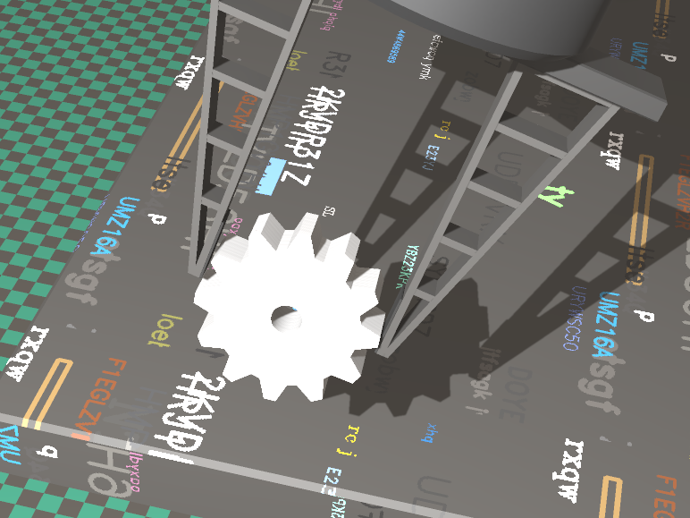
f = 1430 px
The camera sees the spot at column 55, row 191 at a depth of 2.122 metres.
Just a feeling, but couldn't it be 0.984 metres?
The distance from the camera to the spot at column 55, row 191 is 2.122 metres.
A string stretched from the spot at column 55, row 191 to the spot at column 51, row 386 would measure 1.667 metres.
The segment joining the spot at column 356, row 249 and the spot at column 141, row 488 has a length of 0.15 metres.
